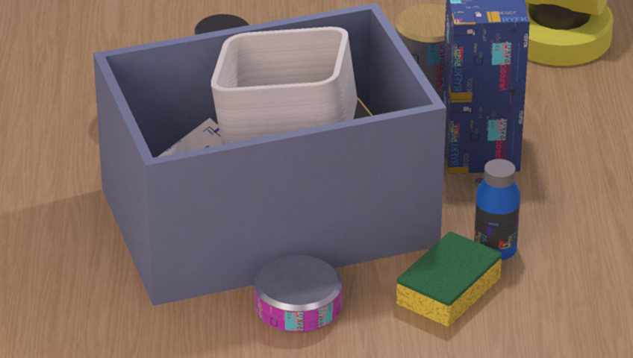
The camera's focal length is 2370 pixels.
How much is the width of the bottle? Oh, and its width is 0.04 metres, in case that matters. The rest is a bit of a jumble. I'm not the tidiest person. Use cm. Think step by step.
Real size = 4.0 cm (your figure)
There's nothing to calculate: the width is 4.0 cm.
